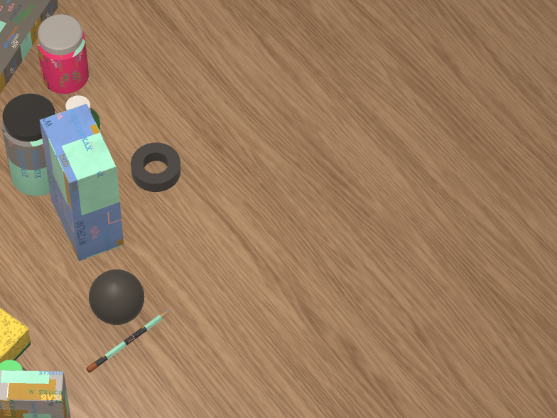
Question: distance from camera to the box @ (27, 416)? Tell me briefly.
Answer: Estimated at 7.2 feet.

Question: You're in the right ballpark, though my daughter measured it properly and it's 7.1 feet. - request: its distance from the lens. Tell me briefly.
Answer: The depth is 7.1 feet.

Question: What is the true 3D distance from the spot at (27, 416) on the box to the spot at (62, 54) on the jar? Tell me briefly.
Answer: 1.7 feet

